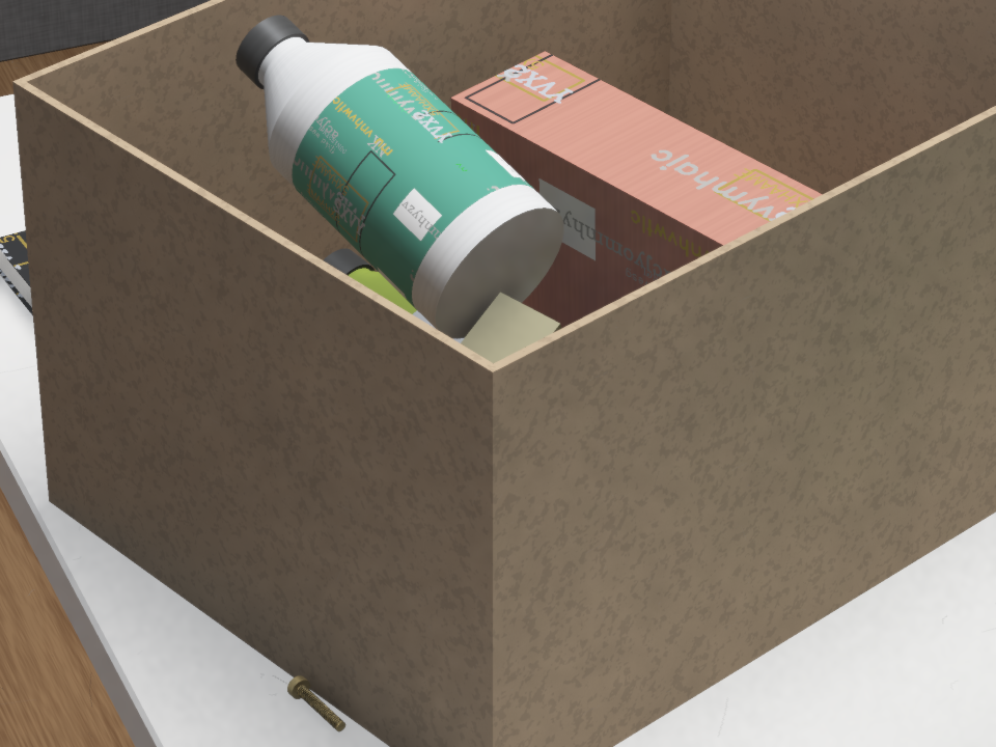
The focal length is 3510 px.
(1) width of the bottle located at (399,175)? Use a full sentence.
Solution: The true width of the bottle located at (399,175) is 0.07 metres.
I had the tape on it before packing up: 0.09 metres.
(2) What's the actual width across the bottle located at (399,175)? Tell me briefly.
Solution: The width of the bottle located at (399,175) is 0.09 metres.
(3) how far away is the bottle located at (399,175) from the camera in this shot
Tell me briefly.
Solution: The depth of the bottle located at (399,175) is 1.9 metres.
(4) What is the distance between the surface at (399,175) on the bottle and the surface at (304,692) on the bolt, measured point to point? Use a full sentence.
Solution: The vector from the surface at (399,175) on the bottle to the surface at (304,692) on the bolt has a length of 0.3 metres.
